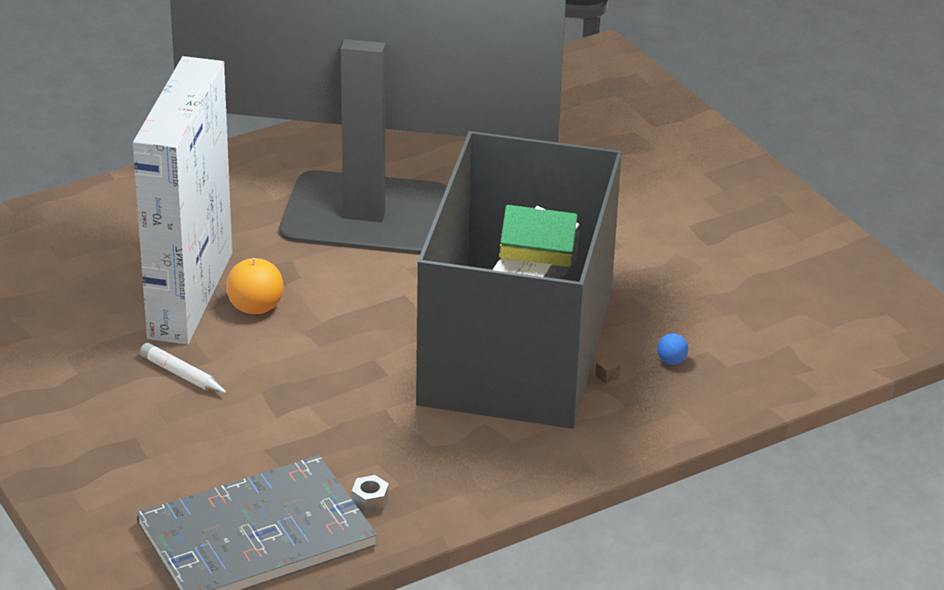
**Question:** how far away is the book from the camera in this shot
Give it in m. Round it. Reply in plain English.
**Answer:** Roughly 2.8m from the viewpoint.

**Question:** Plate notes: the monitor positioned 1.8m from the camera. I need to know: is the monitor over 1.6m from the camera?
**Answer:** yes

